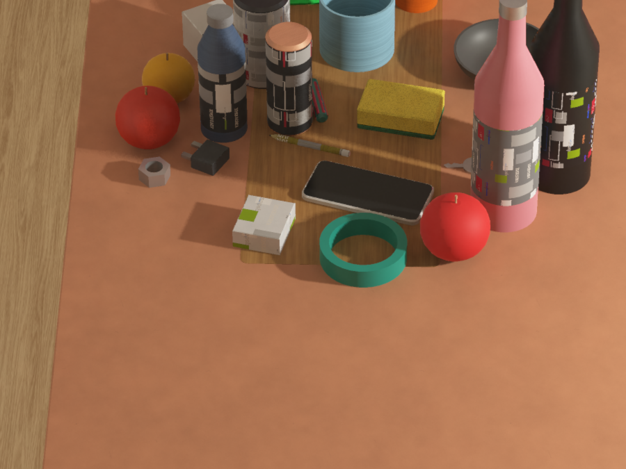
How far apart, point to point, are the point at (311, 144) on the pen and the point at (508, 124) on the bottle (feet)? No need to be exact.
1 foot.
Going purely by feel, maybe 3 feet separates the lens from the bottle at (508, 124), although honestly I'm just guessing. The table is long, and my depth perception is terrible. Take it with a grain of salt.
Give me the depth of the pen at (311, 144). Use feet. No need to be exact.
11 feet.
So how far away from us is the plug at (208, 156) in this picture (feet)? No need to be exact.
11 feet.
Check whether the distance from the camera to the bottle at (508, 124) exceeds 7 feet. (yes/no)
Yes.
